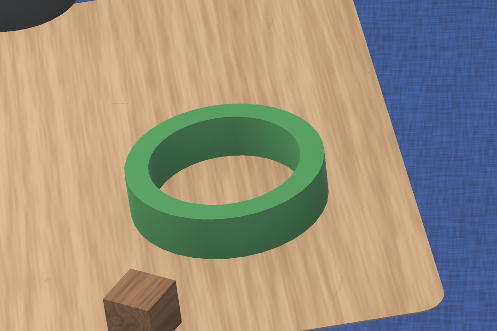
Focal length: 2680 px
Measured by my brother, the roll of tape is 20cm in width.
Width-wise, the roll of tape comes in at 20cm.
